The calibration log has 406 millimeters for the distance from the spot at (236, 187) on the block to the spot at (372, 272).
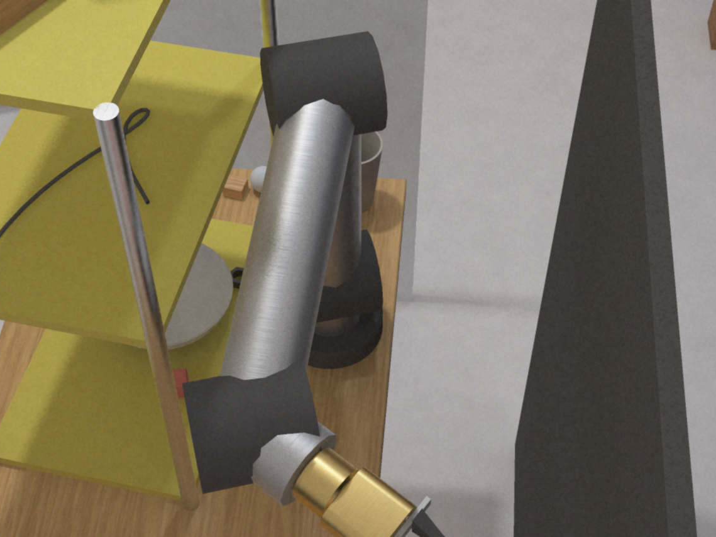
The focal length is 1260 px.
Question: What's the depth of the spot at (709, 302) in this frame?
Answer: 3081 millimeters.

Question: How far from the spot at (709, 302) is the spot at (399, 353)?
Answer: 778 millimeters.

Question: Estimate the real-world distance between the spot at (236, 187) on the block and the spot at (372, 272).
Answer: 406 millimeters.

